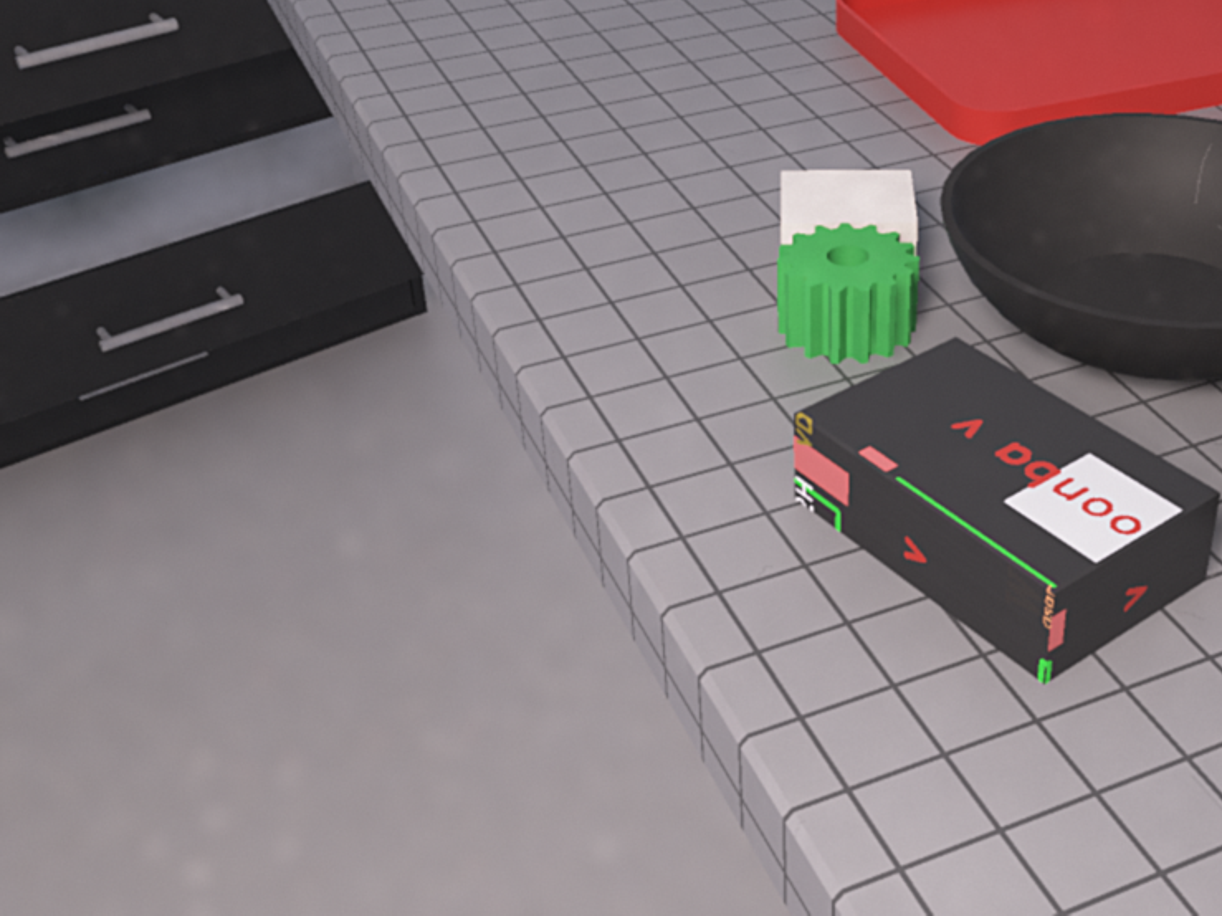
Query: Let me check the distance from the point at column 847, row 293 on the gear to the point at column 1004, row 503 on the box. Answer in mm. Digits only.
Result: 108
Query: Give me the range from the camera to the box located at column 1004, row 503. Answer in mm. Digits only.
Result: 375
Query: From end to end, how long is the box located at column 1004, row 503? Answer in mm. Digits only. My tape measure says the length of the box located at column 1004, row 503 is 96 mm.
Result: 96
